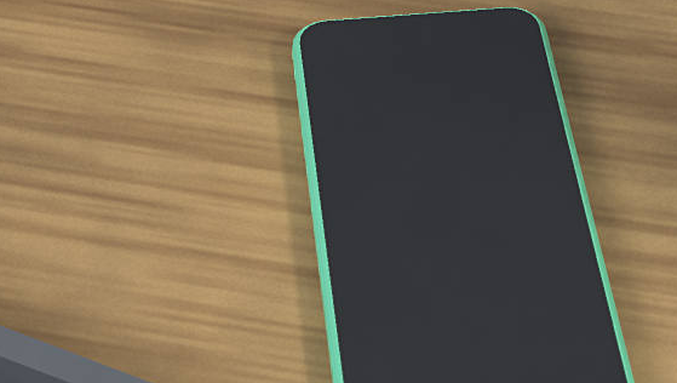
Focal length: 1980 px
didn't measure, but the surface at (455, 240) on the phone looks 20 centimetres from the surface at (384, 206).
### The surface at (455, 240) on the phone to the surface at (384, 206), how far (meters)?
0.021

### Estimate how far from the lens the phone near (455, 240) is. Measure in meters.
0.483

